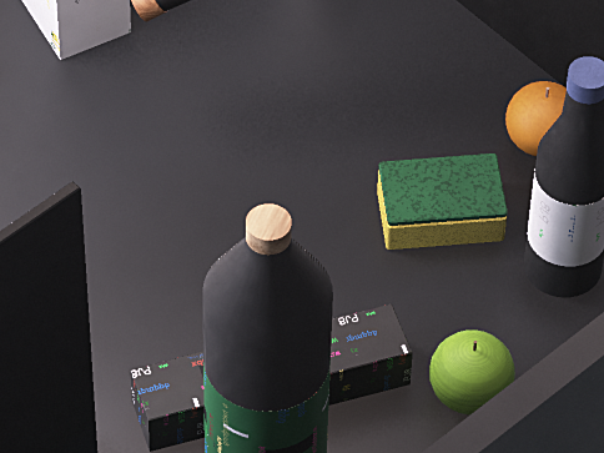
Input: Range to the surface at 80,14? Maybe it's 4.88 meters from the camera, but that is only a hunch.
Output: 2.49 meters.
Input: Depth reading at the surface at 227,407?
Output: 2.14 meters.
